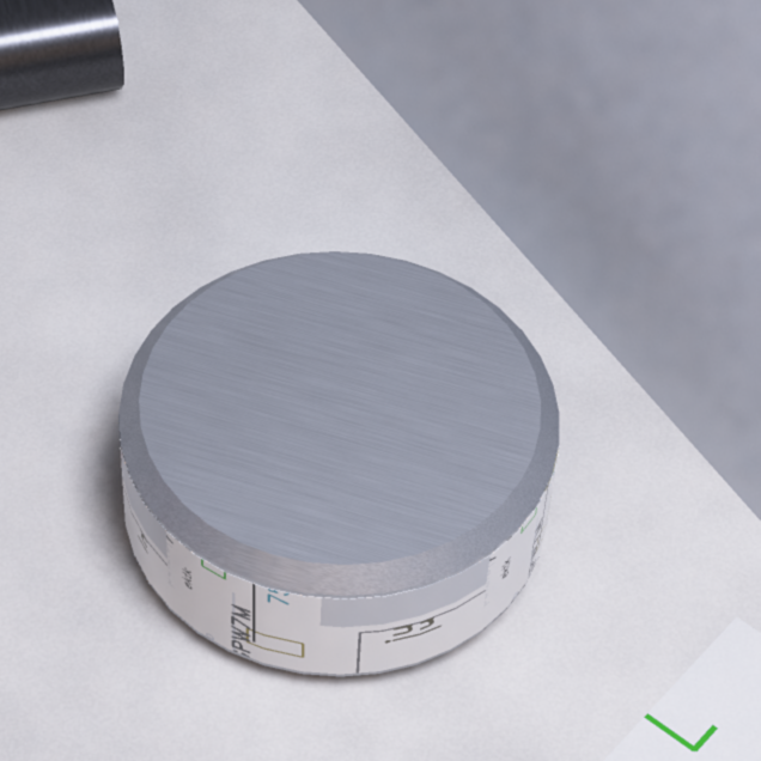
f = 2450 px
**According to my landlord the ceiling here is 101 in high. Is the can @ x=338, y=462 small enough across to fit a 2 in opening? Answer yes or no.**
No

